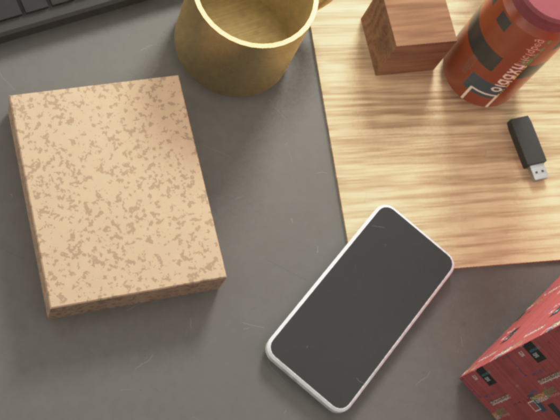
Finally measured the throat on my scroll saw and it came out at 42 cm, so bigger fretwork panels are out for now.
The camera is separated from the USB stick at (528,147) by 86 cm.
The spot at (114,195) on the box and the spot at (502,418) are 30 cm apart.
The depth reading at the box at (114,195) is 75 cm.
